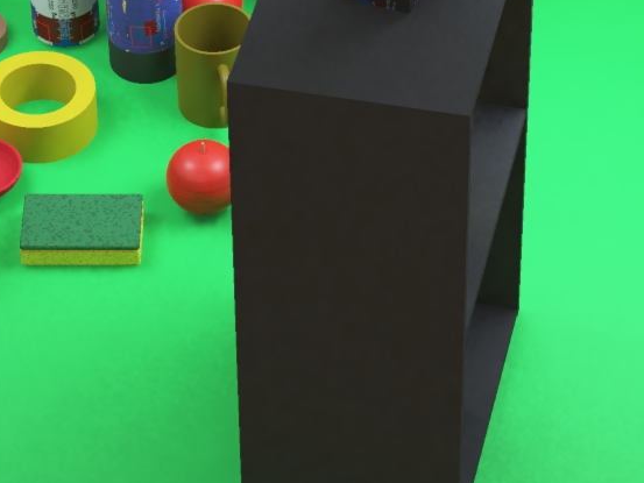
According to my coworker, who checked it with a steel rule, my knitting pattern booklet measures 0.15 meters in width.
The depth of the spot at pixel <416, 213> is 2.76 meters.
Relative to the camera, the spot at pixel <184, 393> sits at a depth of 3.17 meters.
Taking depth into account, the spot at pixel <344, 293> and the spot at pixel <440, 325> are 0.08 meters apart.
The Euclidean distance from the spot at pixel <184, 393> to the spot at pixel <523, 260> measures 0.36 meters.
